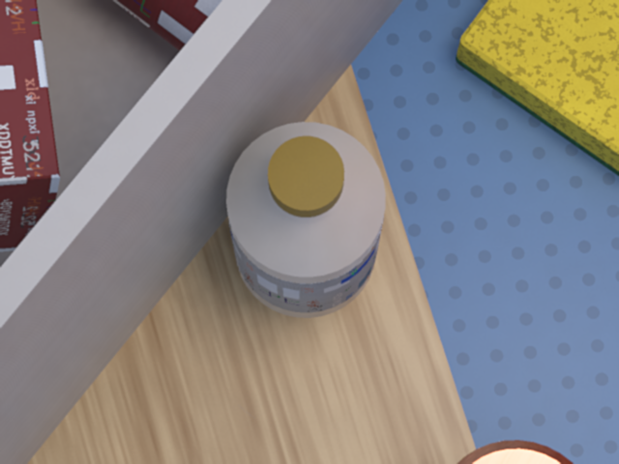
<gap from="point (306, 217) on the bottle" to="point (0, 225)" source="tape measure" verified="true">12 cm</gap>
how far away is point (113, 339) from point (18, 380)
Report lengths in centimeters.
Approximately 11.2 centimeters.
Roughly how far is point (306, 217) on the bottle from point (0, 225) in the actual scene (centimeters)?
12 centimeters.
